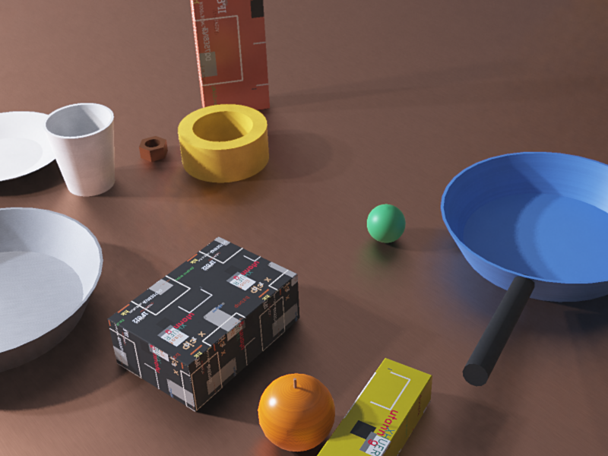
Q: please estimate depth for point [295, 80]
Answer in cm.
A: 131.9 cm
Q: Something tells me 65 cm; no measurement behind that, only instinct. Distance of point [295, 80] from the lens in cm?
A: 131.9 cm
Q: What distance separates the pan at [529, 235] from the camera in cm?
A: 99.7 cm
